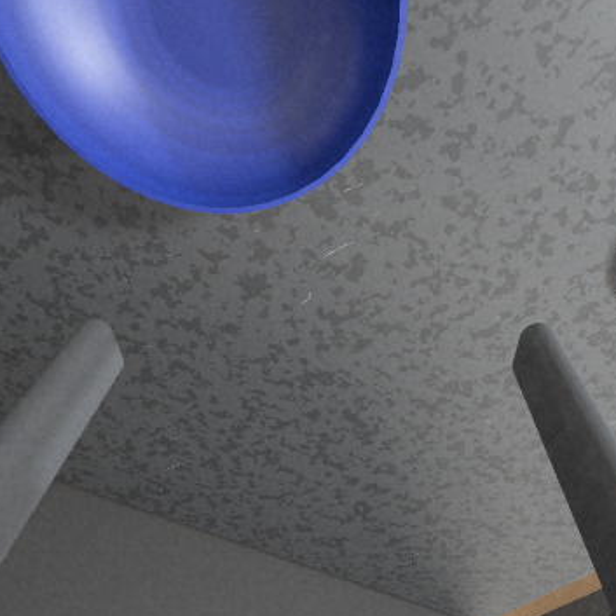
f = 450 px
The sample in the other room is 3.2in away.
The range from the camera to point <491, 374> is 12.8in.
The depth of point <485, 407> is 13.6in.
